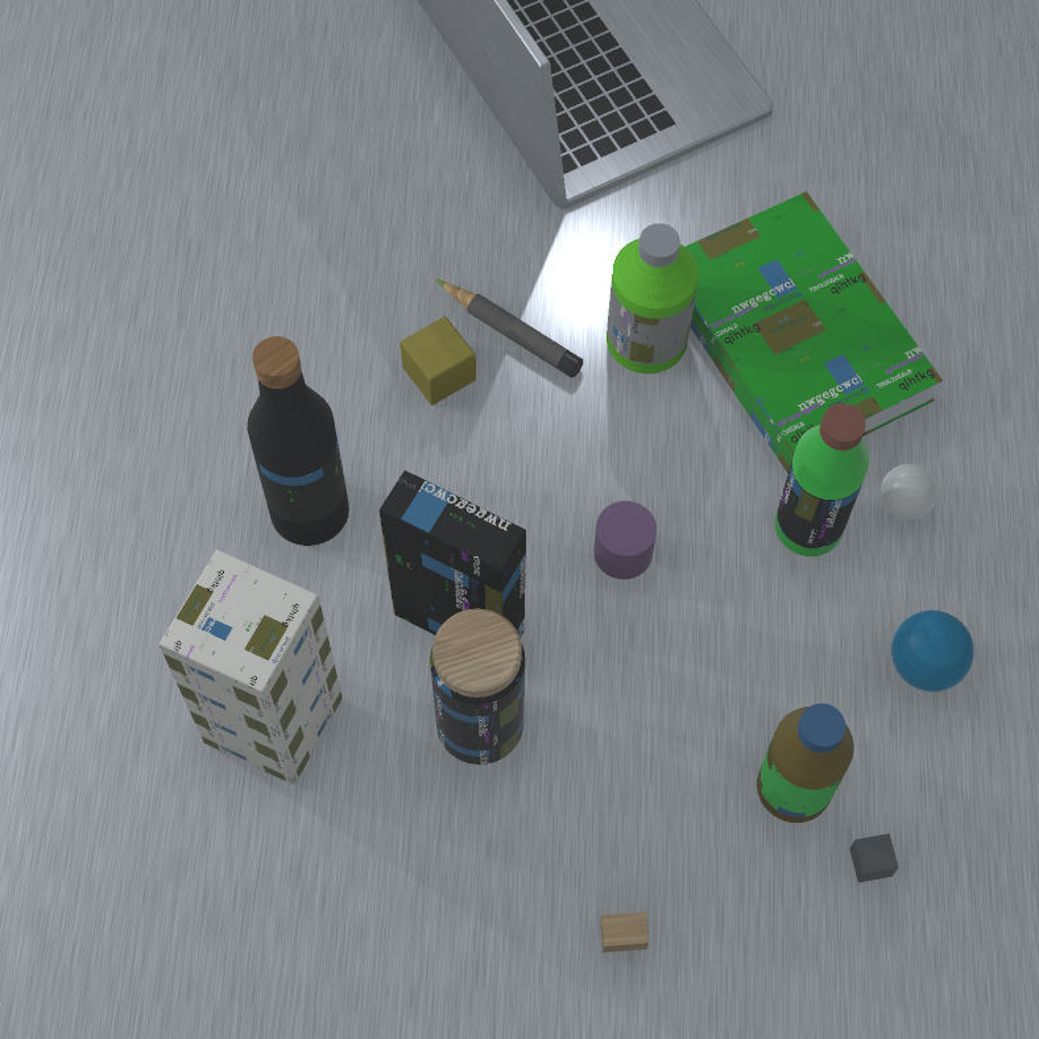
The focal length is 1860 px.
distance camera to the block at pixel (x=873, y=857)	1.29 m.
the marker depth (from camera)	1.47 m.
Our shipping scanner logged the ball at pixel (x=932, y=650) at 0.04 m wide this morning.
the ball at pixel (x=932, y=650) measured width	0.04 m.
